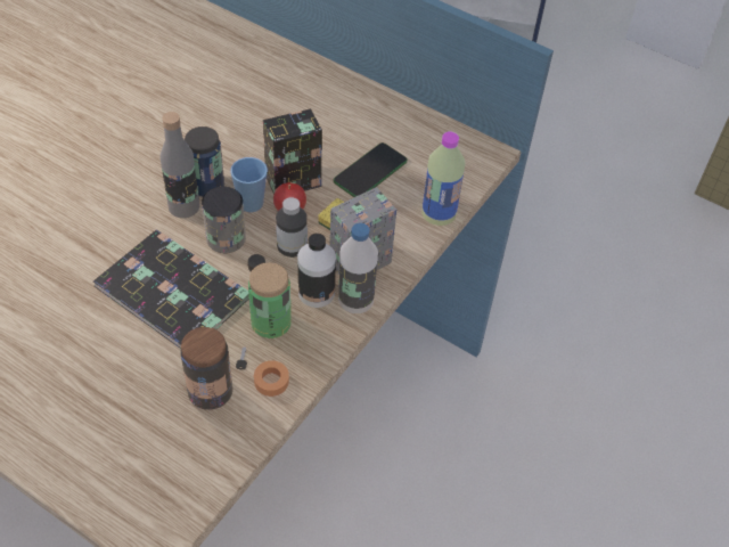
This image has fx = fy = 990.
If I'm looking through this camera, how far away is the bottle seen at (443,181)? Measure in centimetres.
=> 181
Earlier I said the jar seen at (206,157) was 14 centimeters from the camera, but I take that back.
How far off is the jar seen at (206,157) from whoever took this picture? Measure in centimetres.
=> 183
